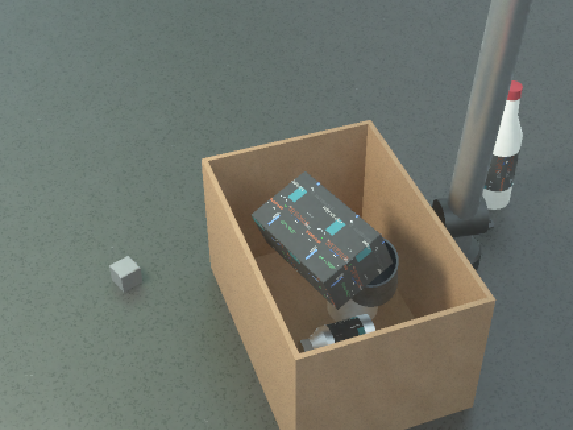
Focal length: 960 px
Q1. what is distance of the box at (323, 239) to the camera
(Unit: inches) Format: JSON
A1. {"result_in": 48.5}

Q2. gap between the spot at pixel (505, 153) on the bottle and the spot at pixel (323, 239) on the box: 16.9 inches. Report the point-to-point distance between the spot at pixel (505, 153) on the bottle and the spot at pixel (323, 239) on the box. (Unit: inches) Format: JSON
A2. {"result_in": 16.9}

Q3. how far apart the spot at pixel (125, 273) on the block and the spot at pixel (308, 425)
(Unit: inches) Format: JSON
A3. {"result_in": 16.2}

